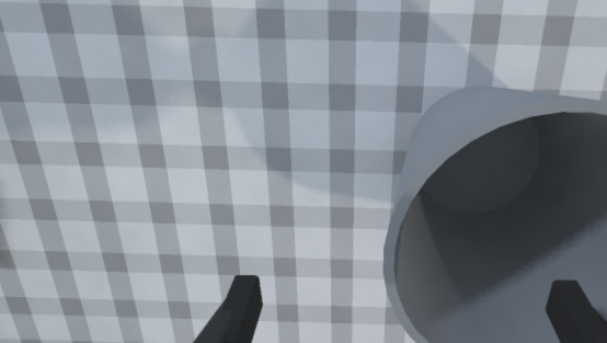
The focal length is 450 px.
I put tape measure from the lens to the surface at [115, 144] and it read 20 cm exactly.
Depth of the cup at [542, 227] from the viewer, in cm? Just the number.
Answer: 15.6
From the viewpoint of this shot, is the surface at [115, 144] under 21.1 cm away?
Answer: Yes
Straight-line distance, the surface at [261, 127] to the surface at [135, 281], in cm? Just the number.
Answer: 10.1
